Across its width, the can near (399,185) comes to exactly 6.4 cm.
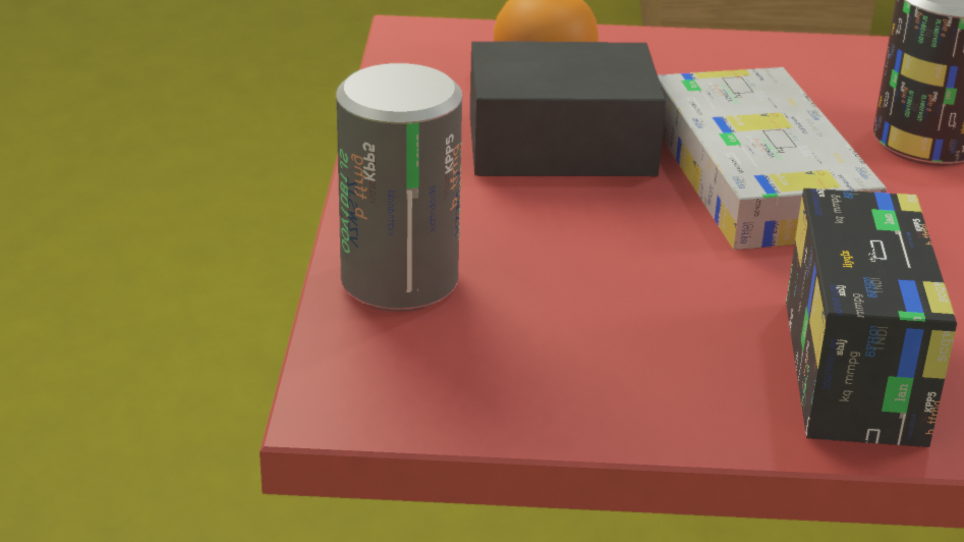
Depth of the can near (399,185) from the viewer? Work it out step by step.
Actual size = 6.4 cm, as given
Endpoints: (339, 187), (459, 187)
Size in the image = 459 − 339 = 120 px
Focal length ≈ 1550 px
Distance from the camera = focal length × actual size / size in the image = 1550 × 6.4 / 120 = 82.7 cm
